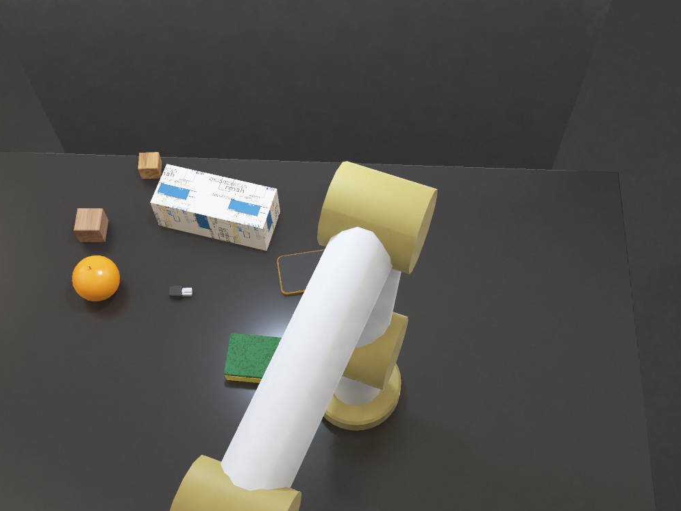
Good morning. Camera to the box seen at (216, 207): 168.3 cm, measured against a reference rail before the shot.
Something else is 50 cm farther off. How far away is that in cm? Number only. 218.3
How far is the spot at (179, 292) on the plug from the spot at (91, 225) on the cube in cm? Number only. 21.6
